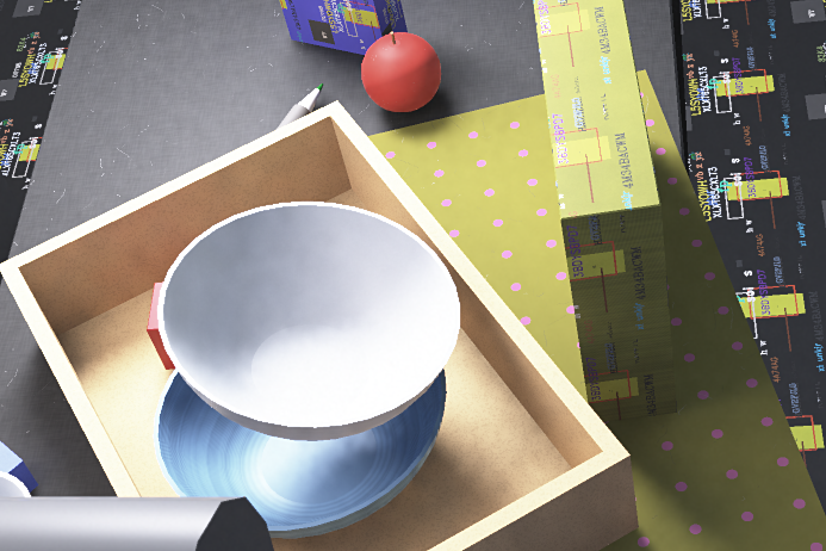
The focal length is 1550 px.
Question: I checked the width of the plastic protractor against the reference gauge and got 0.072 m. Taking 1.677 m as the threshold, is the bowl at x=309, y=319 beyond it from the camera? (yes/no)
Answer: No.

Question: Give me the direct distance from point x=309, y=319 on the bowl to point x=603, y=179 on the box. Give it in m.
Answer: 0.237 m.

